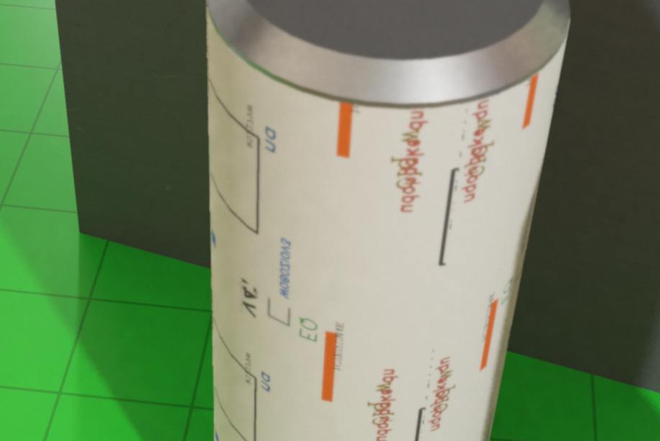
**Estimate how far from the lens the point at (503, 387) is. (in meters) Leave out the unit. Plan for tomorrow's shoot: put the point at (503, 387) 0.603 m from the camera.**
0.32

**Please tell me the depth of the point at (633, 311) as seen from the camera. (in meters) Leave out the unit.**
0.307

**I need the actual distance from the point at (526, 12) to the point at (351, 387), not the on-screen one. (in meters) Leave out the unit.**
0.067

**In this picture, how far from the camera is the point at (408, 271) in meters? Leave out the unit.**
0.204

